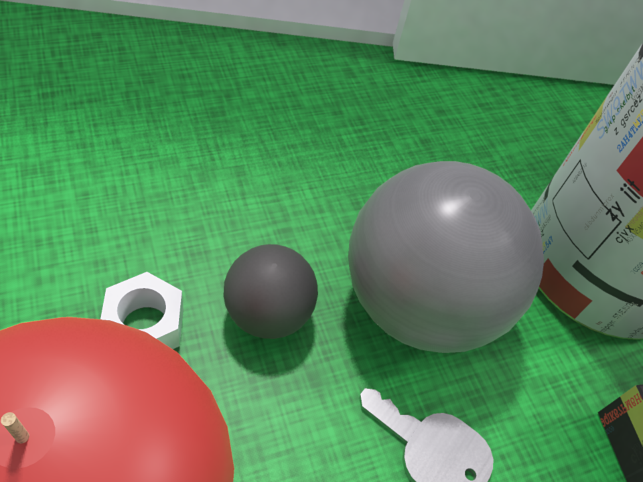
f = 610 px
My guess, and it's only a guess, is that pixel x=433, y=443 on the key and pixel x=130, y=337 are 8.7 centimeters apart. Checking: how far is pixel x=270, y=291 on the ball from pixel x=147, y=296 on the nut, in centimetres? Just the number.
5
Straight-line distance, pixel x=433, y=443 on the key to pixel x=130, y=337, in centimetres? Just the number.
11.2
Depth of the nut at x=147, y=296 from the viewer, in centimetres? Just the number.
22
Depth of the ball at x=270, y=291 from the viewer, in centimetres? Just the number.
20.1
